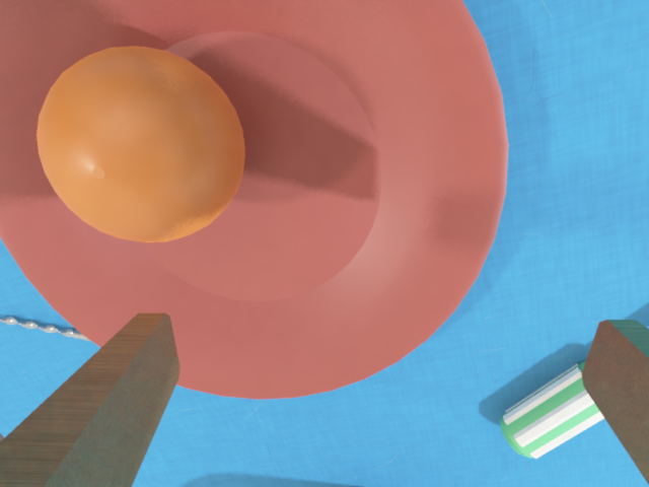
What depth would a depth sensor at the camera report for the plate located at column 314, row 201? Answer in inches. Close to 6.4in.
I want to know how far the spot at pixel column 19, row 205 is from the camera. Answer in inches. Somewhere near 6.2in.
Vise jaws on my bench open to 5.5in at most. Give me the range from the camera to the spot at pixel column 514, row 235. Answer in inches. Estimated at 6.6in.
